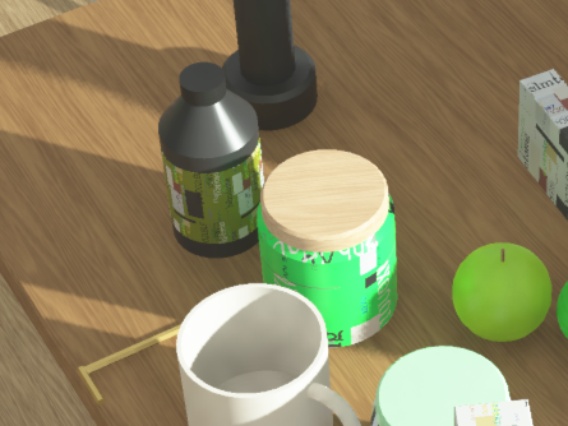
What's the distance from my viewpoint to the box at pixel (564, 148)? 131.1 centimetres
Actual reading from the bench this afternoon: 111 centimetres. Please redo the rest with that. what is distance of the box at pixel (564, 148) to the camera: 111 centimetres
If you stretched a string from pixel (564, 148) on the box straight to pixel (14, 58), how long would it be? 38.7 centimetres
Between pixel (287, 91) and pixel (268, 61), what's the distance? 2.3 centimetres
